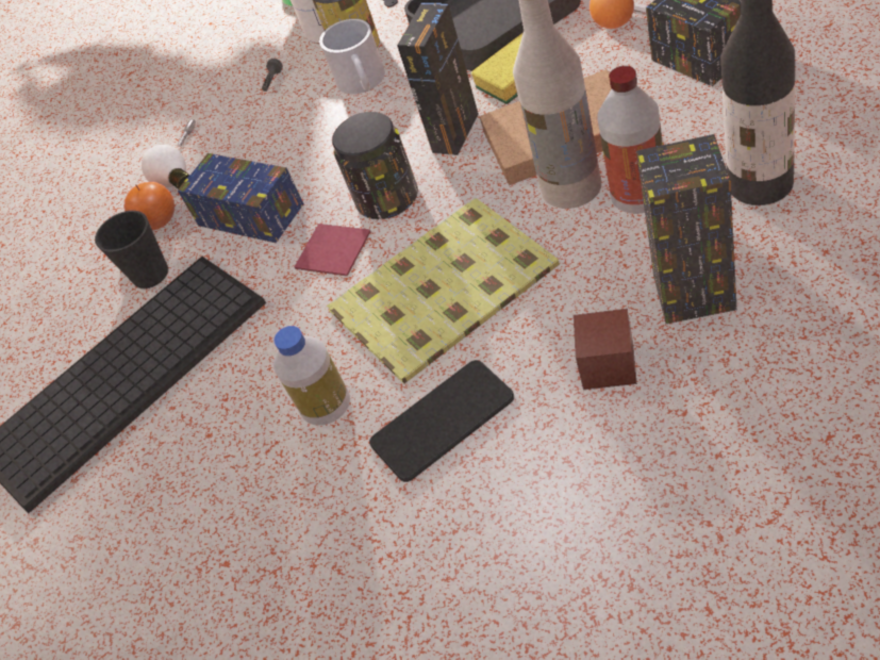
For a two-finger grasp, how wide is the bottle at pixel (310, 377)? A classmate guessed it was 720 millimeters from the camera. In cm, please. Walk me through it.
Distance: about 113.5 cm
Edge pixels: (284, 387), (332, 361)
Apparent span = sqrt((332 - 284)^2 + (387 - 361)^2) = 55 px
Focal length: about 1080 px
Actual span = distance * apparent span / focal length = 113.5 * 55 / 1080 = 5.8 cm
